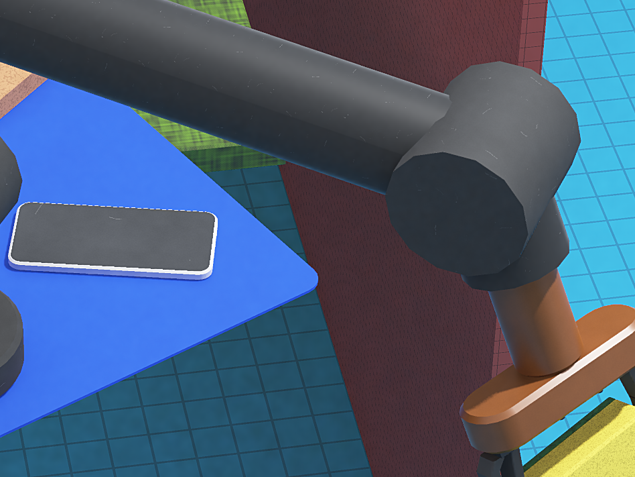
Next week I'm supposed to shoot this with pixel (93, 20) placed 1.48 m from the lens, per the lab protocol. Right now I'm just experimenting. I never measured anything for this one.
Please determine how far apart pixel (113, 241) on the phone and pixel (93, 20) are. 0.4 m
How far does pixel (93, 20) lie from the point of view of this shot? 2.04 m
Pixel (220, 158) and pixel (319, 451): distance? 0.89 m
